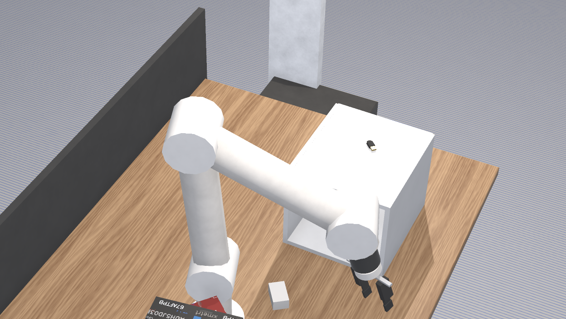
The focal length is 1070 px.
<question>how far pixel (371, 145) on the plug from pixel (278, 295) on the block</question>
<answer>0.42 meters</answer>
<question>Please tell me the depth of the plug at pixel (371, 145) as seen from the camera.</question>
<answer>2.59 meters</answer>
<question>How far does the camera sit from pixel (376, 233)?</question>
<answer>2.13 meters</answer>
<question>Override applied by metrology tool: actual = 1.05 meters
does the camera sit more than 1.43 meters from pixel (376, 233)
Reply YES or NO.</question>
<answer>NO</answer>
